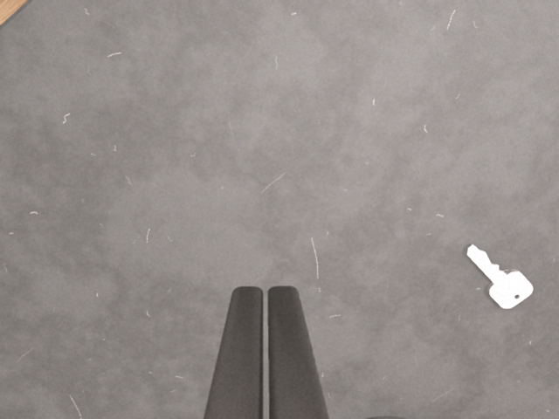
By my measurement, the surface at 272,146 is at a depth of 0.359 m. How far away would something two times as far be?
0.718 m

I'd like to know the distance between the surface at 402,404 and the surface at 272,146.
approx. 0.278 m

